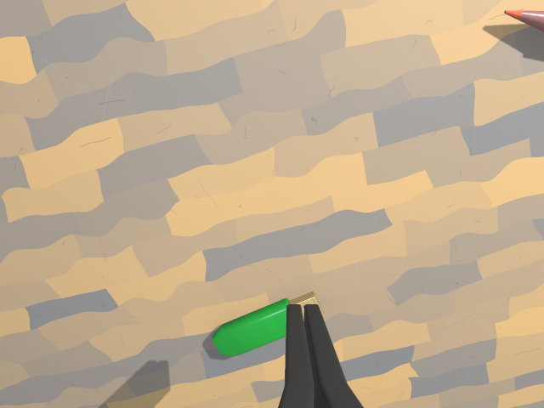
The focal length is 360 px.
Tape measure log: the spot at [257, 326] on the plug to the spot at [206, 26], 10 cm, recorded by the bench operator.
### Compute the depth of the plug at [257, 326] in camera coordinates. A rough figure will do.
13 cm.

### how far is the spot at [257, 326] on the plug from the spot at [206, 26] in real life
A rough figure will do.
10 cm.

